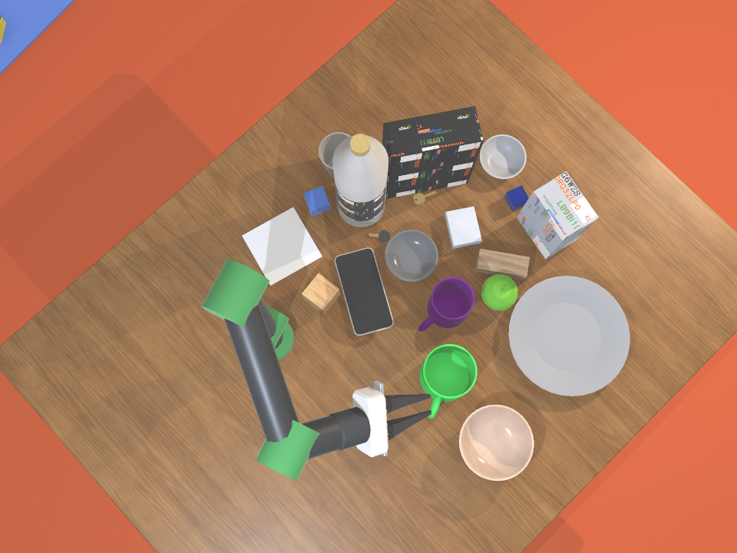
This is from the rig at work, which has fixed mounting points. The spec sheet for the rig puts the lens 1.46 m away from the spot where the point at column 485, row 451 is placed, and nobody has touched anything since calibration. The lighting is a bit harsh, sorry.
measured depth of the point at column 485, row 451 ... 1.46 m
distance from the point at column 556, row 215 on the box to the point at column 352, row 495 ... 0.58 m
